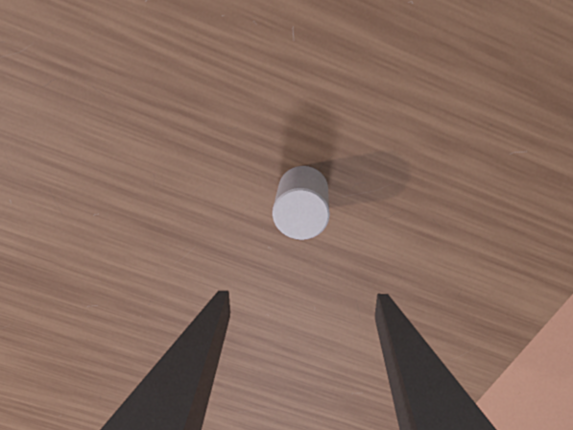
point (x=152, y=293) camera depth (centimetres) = 29
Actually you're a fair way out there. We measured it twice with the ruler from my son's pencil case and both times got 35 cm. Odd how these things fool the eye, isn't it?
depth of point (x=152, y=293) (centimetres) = 35
